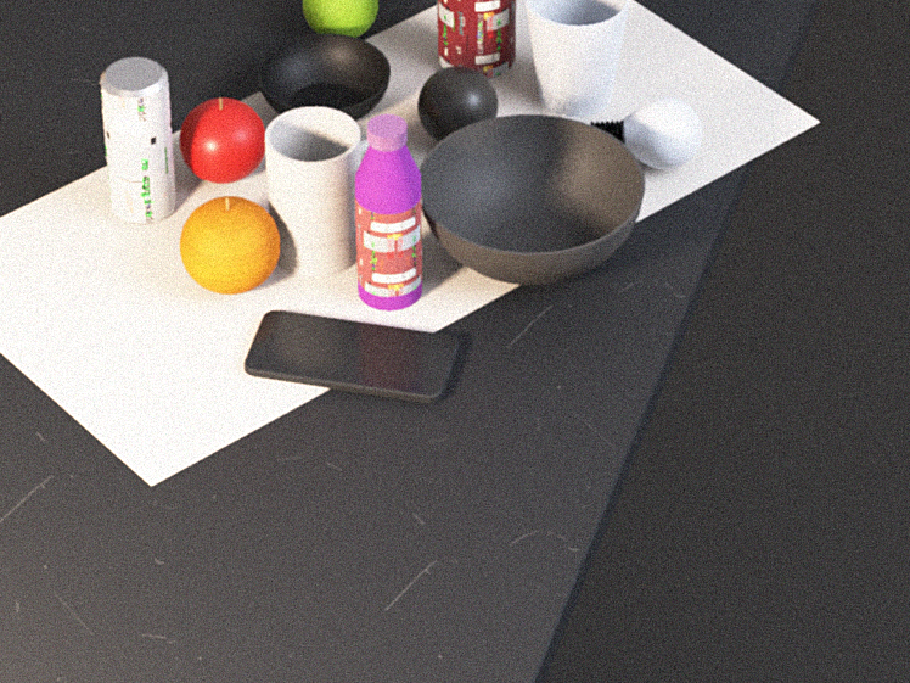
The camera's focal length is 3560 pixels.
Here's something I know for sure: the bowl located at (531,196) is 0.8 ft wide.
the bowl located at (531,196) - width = 0.8 ft
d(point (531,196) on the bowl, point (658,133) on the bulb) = 0.5 ft
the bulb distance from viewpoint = 13.2 ft
